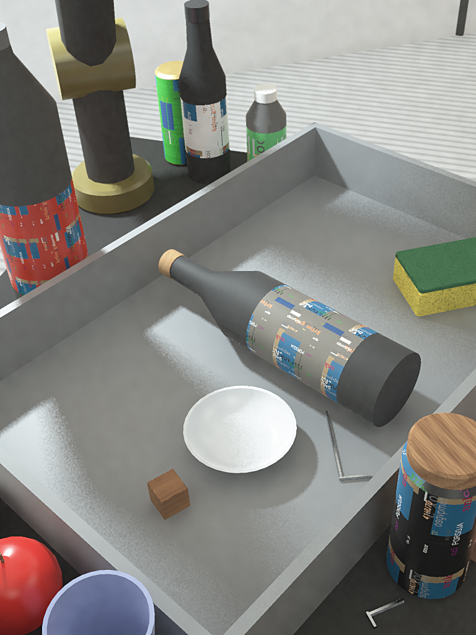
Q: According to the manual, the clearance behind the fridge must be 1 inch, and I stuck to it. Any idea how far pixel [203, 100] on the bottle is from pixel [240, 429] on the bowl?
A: 18.1 inches
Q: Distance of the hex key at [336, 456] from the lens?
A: 27.3 inches
